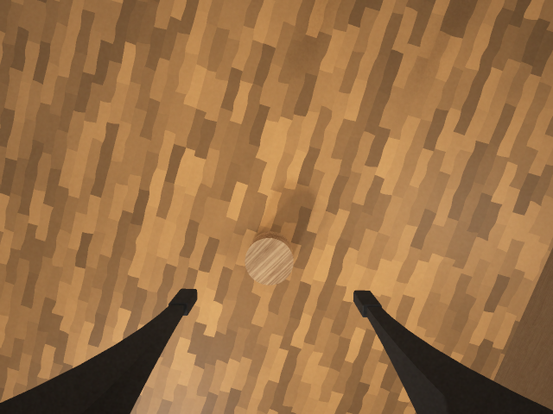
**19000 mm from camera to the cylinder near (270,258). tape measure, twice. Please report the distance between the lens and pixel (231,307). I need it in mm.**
251 mm

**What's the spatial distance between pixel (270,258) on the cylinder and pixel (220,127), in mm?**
128 mm

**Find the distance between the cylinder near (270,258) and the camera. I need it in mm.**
About 215 mm, going by the photo. Is 19000 mm a typo?

